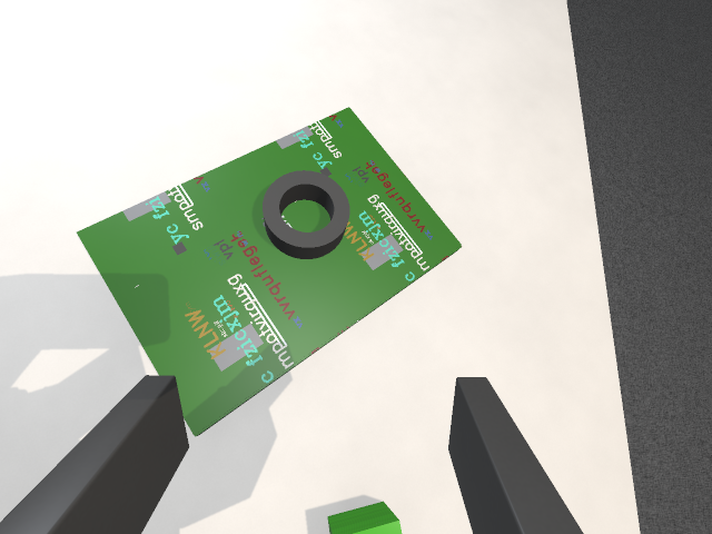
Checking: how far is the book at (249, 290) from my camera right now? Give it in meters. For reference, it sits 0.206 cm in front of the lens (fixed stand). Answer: Roughly 0.206 m. The 0.206 cm figure must have the wrong number or unit.
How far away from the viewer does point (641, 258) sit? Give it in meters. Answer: 1.053 m
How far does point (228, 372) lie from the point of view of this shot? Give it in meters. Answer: 0.19 m
